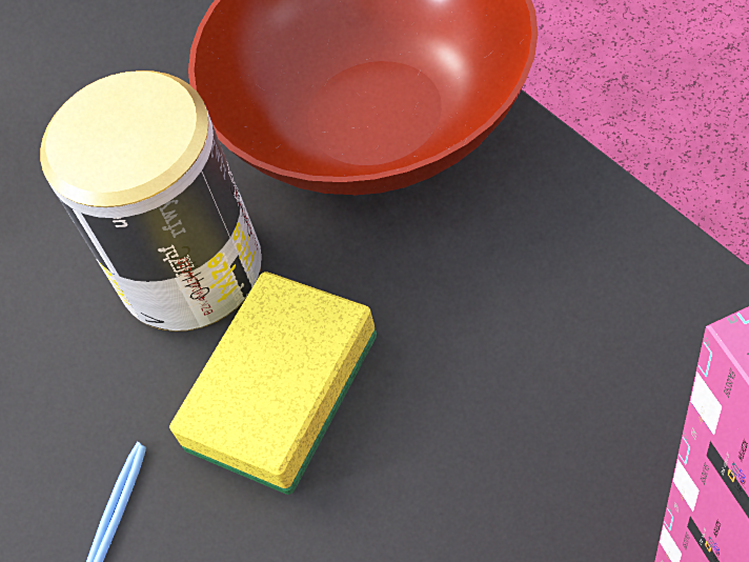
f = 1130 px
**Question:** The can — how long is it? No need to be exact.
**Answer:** 13 centimetres

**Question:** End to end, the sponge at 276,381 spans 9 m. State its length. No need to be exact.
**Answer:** 9 m can't be right. It looks like about 9 centimetres.

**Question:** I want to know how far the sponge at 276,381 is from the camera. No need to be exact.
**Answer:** 50 centimetres

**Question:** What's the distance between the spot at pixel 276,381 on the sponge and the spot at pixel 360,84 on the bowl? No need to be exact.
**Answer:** 19 centimetres

